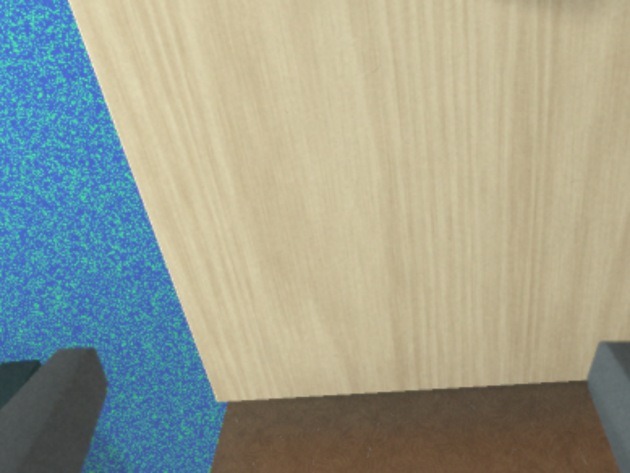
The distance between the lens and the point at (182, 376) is 74.8 inches.
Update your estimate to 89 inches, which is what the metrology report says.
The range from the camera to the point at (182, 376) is 89 inches.
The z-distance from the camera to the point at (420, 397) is 32.2 inches.
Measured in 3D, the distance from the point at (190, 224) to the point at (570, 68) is 16 inches.
